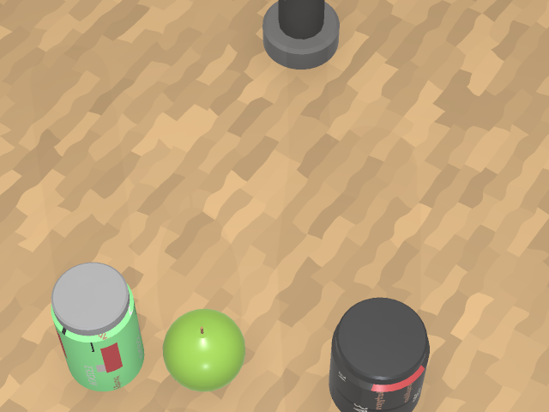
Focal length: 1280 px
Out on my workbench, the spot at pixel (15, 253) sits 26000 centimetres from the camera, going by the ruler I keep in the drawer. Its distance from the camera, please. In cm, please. That 26000 centimetres doesn't fit this picture. I'd estimate 131.4 centimetres.
